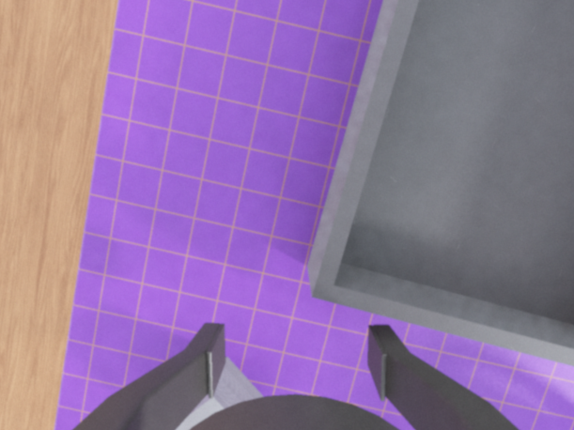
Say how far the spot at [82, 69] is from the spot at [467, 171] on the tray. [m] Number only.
1.202
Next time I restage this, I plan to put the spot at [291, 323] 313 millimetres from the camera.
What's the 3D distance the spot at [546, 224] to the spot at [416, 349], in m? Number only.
0.102
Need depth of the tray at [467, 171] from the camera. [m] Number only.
0.181
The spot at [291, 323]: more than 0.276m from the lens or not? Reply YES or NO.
NO
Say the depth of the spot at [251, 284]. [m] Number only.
0.196
